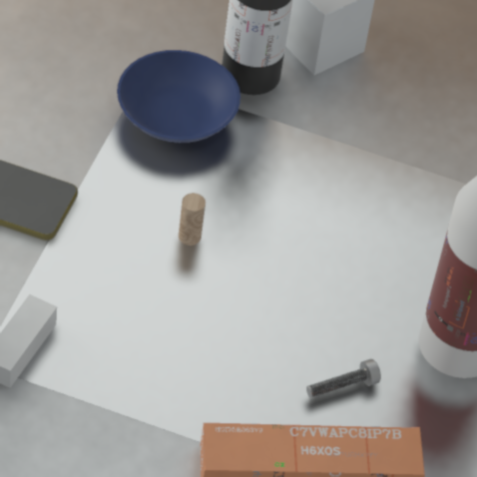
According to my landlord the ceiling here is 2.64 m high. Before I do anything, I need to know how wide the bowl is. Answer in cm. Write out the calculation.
Distance from the camera ≈ 194.0 cm
Endpoints: (118, 96), (239, 96)
Span in the image = 239 - 118 = 121 px
Focal length ≈ 2010 px
Real span = distance from the camera * span in the image / focal length = 194.0 * 121 / 2010 = 11.7 cm
